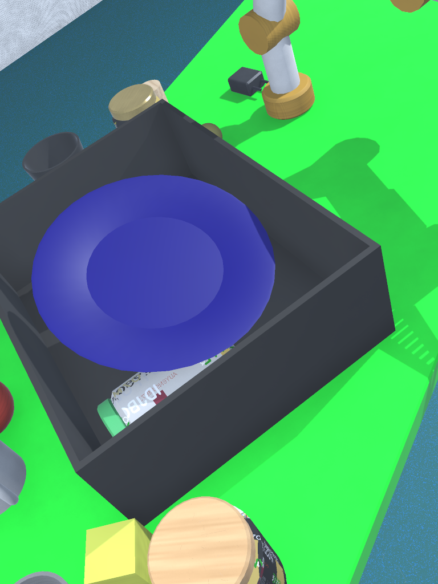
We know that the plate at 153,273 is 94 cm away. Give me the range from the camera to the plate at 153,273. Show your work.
Distance ≈ 94.0 cm (from the question)
So the depth is 94.0 cm.
